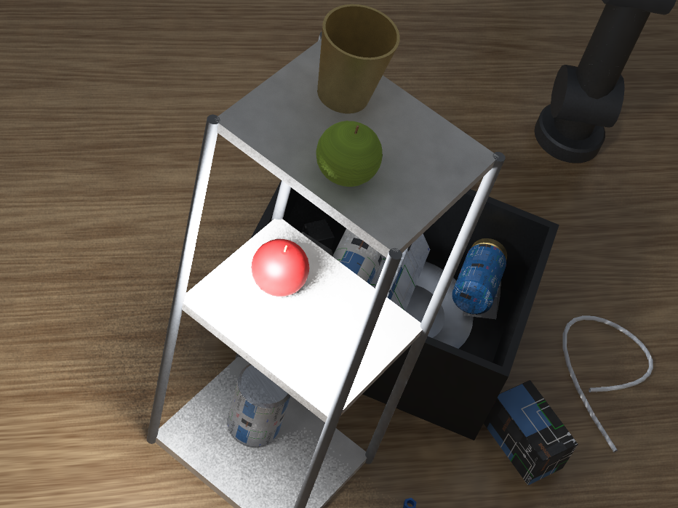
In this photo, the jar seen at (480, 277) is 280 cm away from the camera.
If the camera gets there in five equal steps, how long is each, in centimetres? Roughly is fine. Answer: It works out to 56 cm.
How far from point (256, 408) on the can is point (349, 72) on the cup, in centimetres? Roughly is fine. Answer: I get 81 cm.
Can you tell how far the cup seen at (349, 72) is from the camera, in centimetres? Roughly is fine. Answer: The depth is 197 cm.
